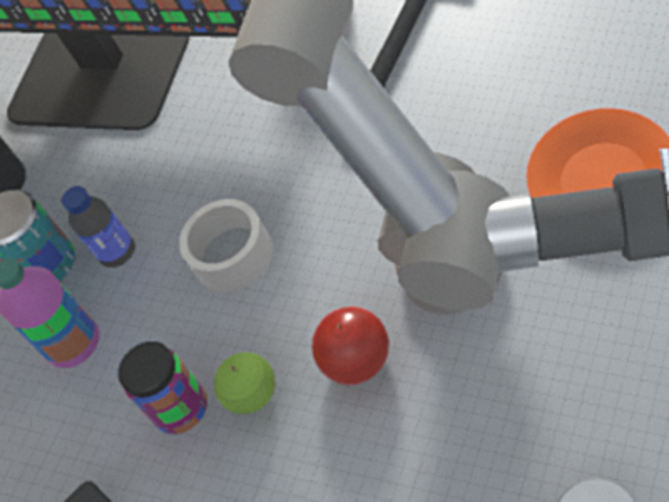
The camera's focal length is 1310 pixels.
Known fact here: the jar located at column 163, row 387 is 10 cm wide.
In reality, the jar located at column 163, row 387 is 10 cm wide.
